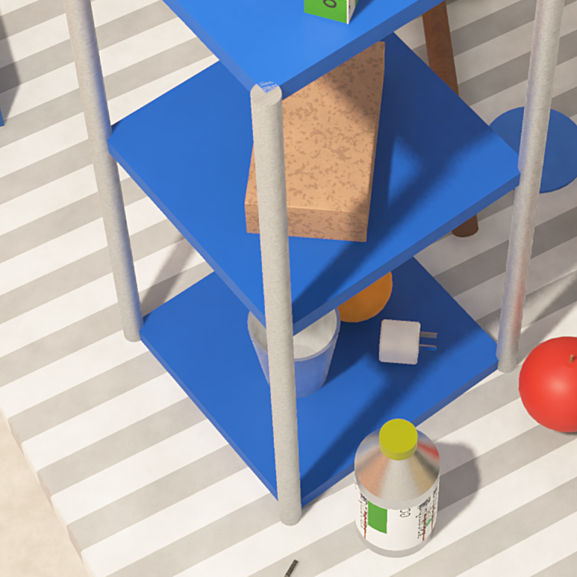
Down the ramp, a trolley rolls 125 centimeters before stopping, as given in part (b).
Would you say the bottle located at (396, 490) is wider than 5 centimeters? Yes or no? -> yes
